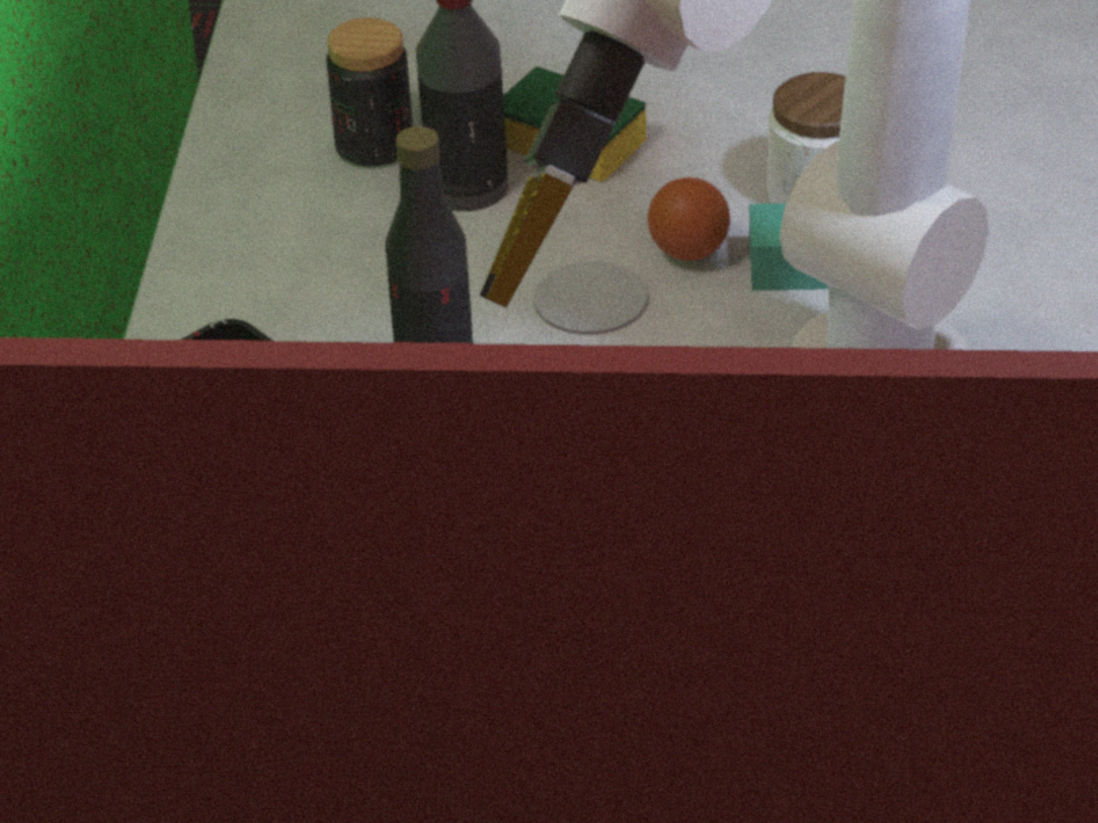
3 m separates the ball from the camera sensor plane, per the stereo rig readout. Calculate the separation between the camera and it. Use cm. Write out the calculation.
Distance = 300.0 cm (given)
Answer: 300.0 cm
